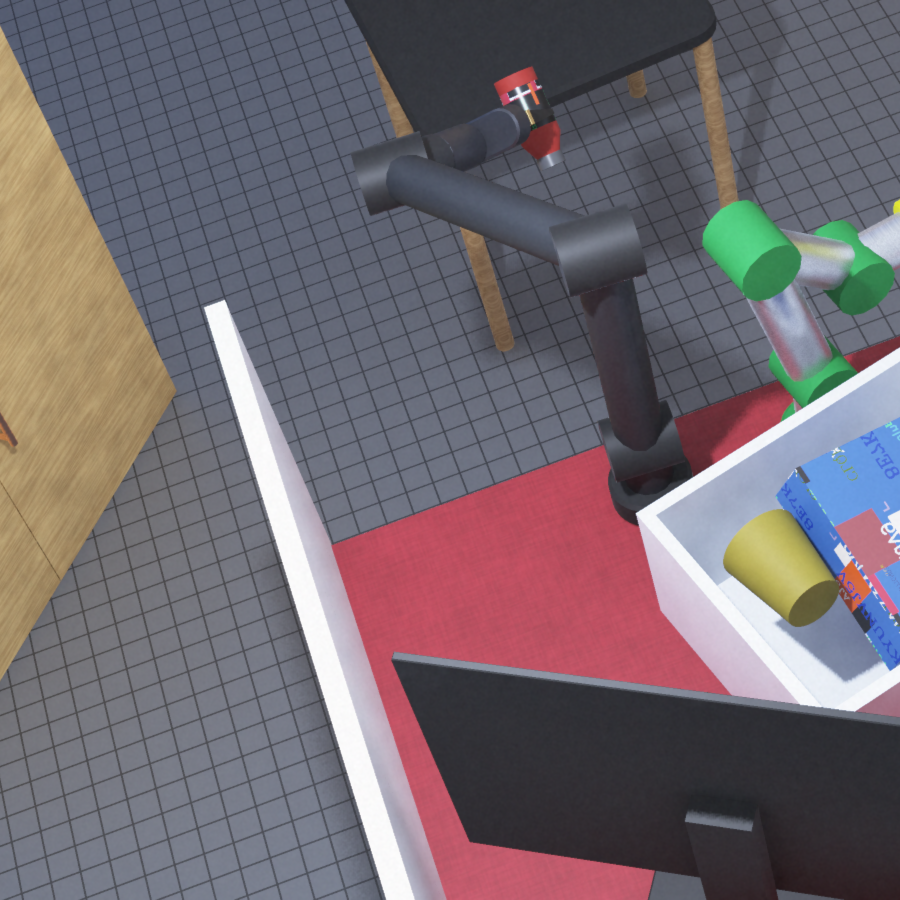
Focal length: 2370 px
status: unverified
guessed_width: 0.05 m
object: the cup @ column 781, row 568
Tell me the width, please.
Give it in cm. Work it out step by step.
Depth ≈ 219.1 cm
Endpoints: (757, 596), (810, 543)
Apparent span = √((810 - 757)² + (596 - 543)²) = 75 px
True span = depth · apparent span / focal length = 219.1 · 75 / 2370 = 6.9 cm
